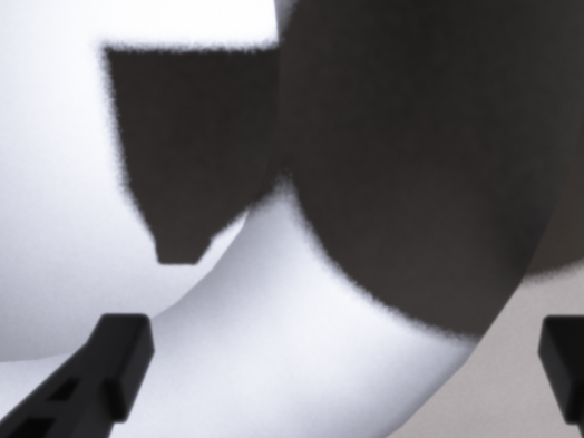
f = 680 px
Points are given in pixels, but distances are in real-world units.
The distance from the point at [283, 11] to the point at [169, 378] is 7.8 cm.
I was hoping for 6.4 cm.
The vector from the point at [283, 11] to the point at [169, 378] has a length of 7.8 cm.
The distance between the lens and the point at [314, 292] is 12.8 cm.
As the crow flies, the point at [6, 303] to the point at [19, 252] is 1.3 cm.
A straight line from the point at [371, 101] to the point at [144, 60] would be 3.8 cm long.
